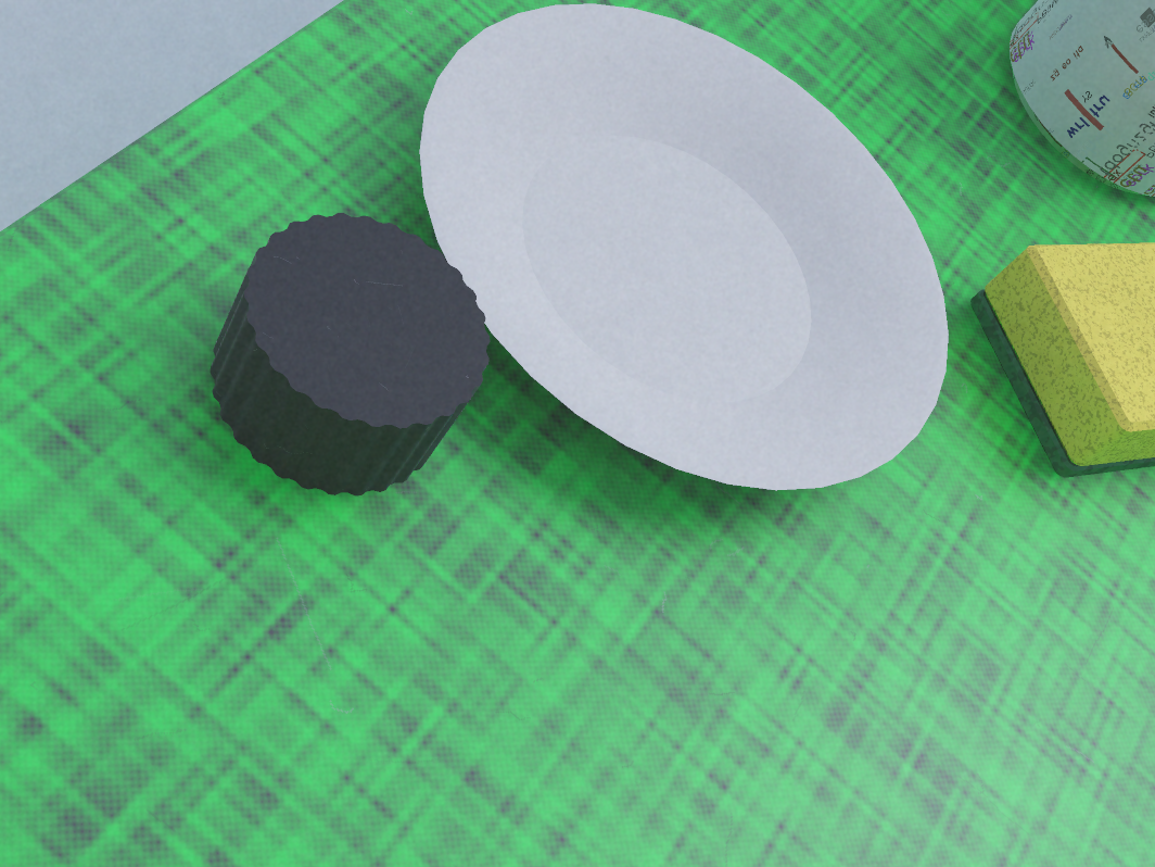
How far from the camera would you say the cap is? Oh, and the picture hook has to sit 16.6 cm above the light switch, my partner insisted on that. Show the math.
Real size ≈ 5.5 cm
Edges: (233, 302), (461, 409)
Size in the image = √((461 − 233)² + (409 − 302)²) = 252 px
Focal length ≈ 1540 px
Distance from the camera = focal length × real size ÷ size in the image = 1540 × 5.5 ÷ 252 = 33.6 cm
